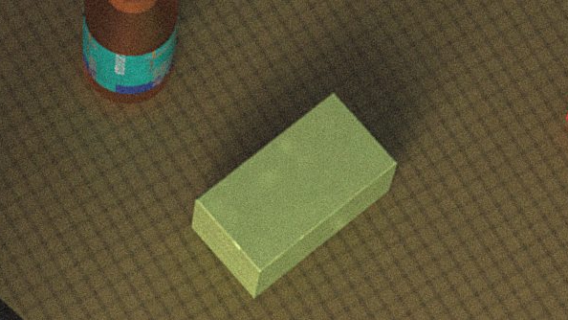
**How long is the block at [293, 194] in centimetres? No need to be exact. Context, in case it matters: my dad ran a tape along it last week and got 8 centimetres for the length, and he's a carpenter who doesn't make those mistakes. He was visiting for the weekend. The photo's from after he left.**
8

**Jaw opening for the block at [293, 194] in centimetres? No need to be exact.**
5

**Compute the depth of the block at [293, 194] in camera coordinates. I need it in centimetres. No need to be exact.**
121

